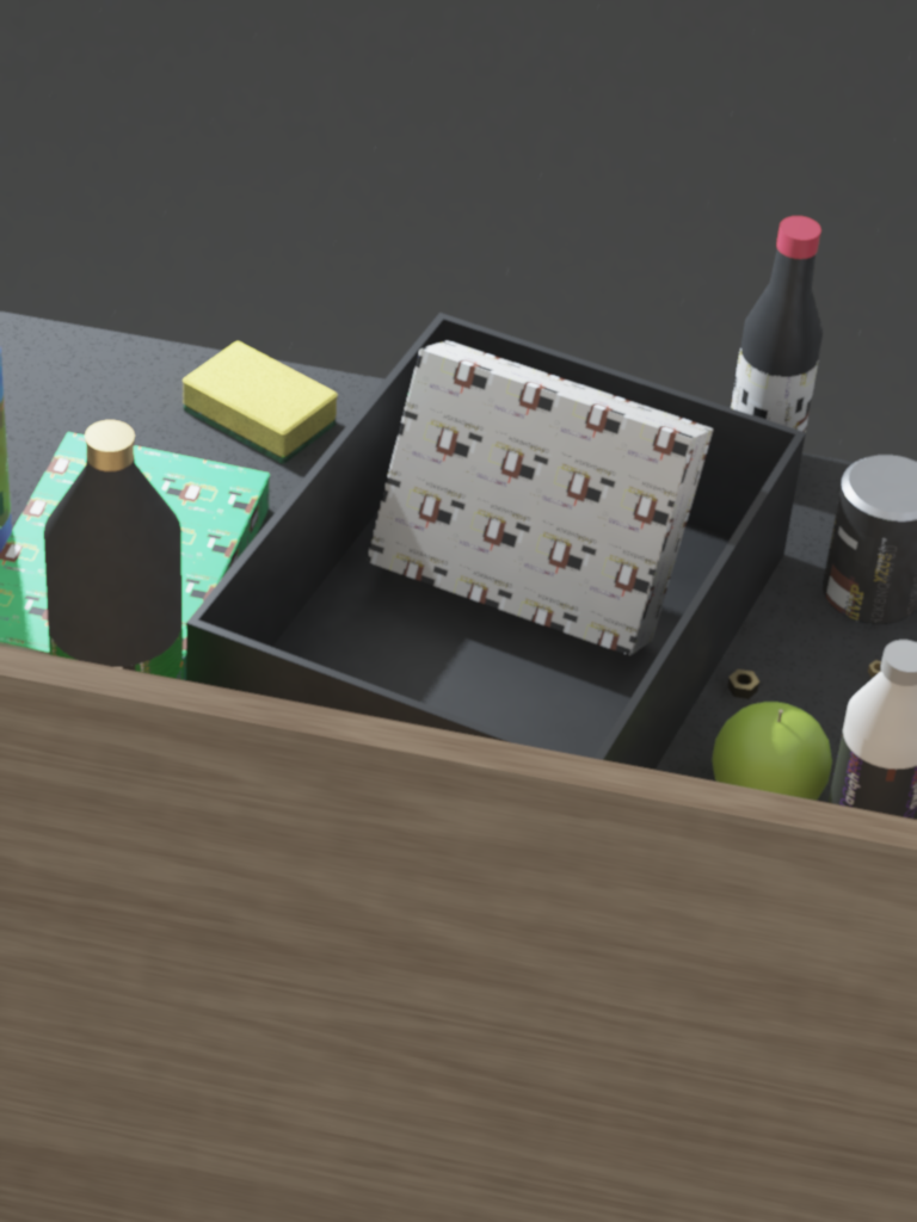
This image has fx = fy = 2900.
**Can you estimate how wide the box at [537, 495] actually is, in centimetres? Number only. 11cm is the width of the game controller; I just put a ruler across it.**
22

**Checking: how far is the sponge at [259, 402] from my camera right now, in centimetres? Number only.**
228

